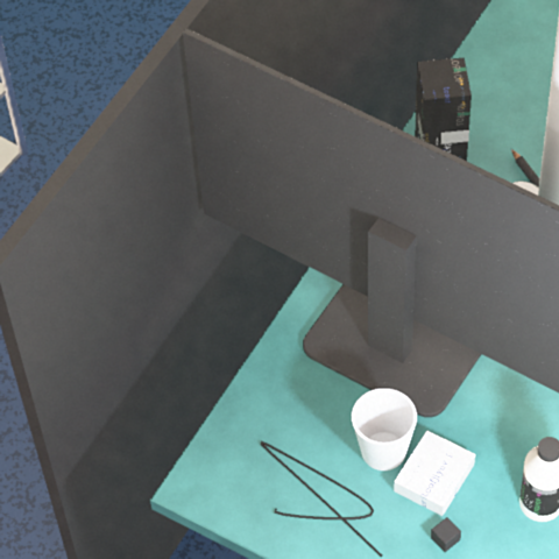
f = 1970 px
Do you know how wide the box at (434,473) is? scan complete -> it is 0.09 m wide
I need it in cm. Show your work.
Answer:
Physical span = 9.0 cm, as given
There's nothing to calculate: the width is 9.0 cm.
